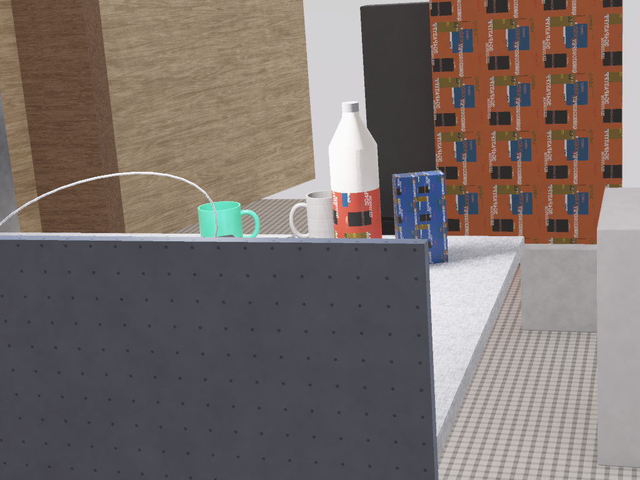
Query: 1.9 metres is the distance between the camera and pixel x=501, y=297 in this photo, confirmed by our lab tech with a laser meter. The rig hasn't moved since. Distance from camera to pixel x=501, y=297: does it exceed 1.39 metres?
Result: yep
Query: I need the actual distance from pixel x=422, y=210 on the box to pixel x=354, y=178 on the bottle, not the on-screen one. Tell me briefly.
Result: 0.15 metres
